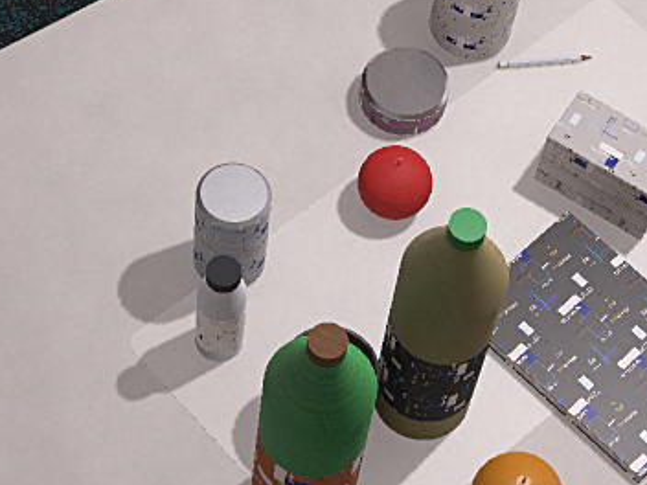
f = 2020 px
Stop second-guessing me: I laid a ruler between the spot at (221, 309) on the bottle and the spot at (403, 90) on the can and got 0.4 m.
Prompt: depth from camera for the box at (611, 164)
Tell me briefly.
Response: The box at (611, 164) is at a depth of 2.3 m.

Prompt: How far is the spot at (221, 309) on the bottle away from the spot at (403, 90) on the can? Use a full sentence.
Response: Measured point to point, the spot at (221, 309) on the bottle and the spot at (403, 90) on the can are 0.4 m apart.

